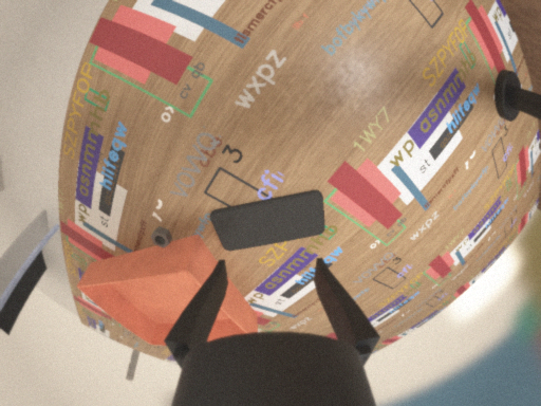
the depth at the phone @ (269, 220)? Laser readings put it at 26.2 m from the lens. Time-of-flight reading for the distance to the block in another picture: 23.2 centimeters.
It looks closer to 26.2 centimeters, so I'd double-check that 26.2 m.
